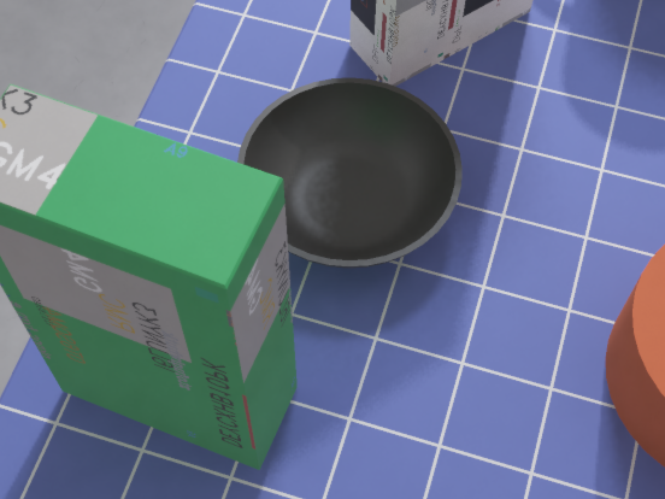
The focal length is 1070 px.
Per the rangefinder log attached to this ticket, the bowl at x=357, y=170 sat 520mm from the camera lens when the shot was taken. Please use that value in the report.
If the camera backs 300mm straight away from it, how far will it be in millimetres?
820mm
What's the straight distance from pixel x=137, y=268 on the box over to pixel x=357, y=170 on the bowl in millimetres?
219mm
